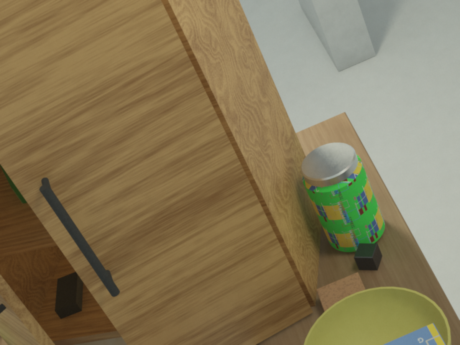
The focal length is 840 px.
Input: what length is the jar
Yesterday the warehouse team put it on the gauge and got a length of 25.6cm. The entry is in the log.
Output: 25.6cm.
